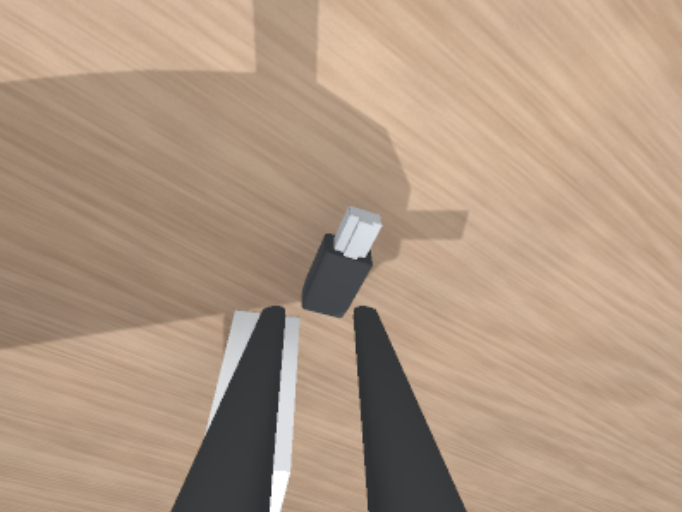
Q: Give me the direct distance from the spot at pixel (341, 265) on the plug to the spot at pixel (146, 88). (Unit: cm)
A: It's about 8.1 centimetres.
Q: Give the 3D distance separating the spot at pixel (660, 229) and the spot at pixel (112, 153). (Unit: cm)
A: Roughly 19.3 centimetres in a straight line.
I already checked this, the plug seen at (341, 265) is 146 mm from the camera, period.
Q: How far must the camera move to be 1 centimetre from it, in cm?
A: That would be 13.6 centimetres.
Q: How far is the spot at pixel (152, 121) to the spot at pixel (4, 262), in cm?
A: It comes to 9.6 centimetres.
